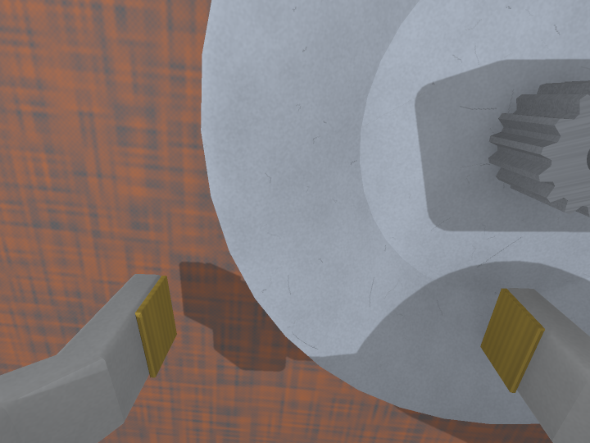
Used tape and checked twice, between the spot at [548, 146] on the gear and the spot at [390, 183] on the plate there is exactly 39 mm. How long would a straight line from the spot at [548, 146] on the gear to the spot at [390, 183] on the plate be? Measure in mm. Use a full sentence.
In the real scene, the spot at [548, 146] on the gear and the spot at [390, 183] on the plate are separated by 39 mm, point to point.

